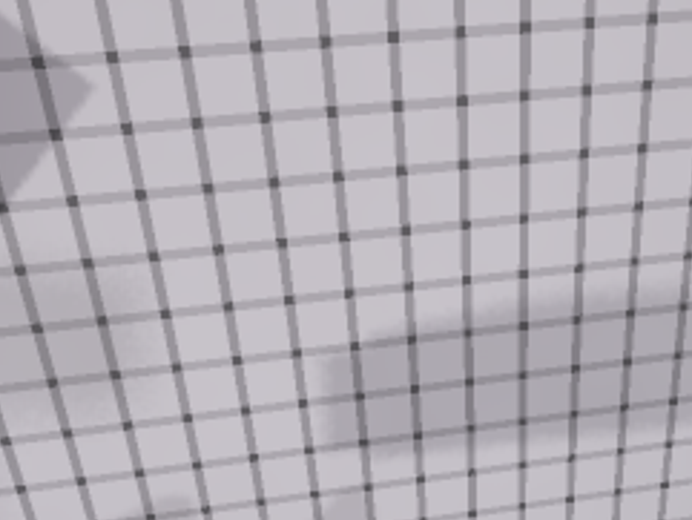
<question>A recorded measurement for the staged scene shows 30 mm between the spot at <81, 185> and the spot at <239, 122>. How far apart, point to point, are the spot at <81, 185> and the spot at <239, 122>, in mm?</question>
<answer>30 mm</answer>
